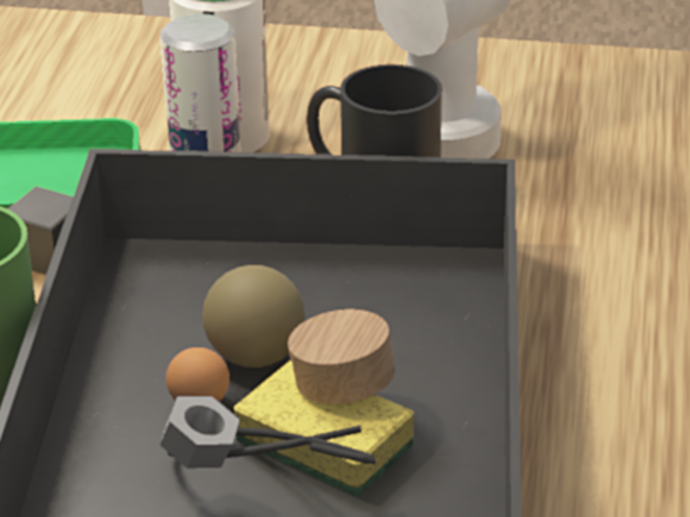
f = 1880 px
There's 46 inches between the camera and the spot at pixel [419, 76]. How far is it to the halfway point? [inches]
23 inches.
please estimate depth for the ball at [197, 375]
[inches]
39.7 inches.
